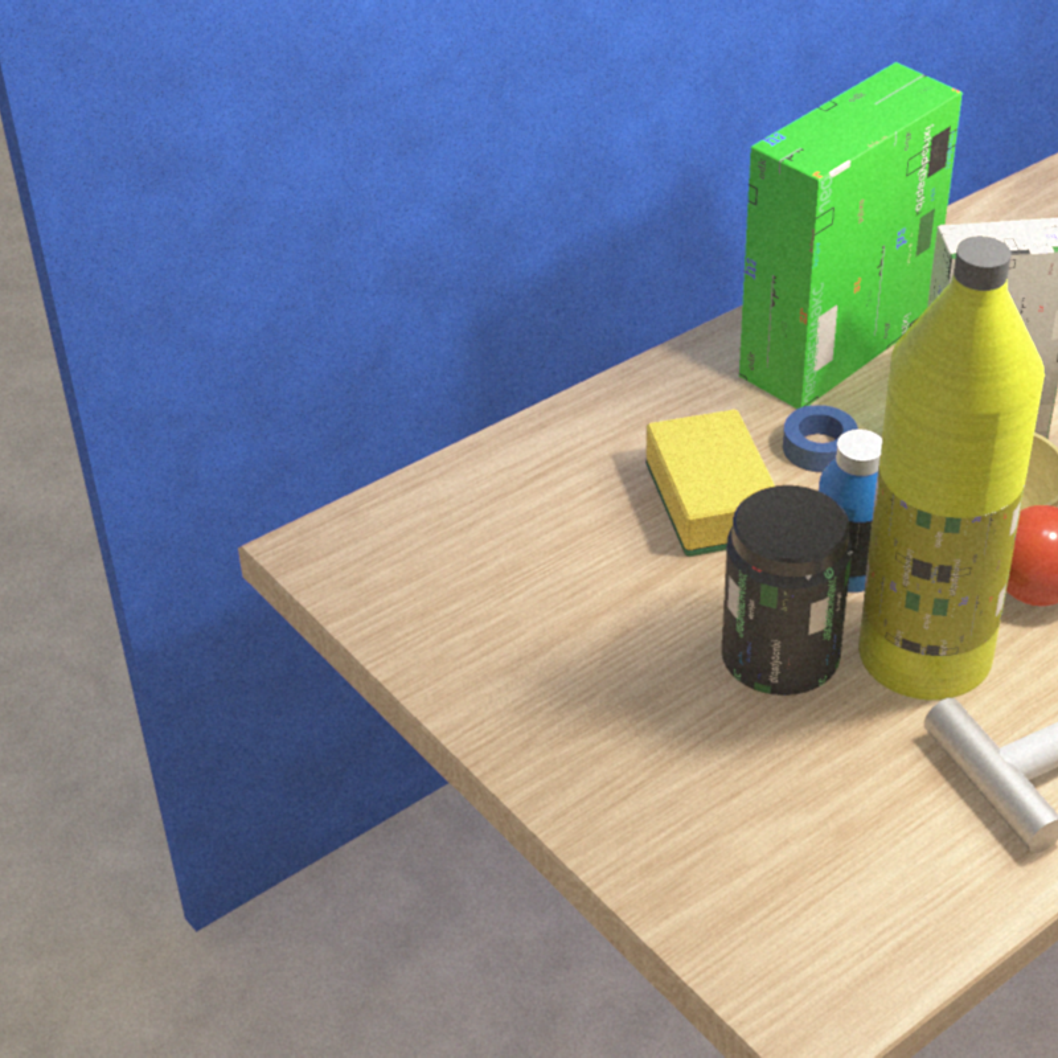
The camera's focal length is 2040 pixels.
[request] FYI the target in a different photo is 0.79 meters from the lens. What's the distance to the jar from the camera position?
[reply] about 1.21 meters
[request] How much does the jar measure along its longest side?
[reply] about 0.13 meters
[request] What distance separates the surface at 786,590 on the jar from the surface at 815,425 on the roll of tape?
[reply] about 0.28 meters
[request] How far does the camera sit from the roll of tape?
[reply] about 1.47 meters
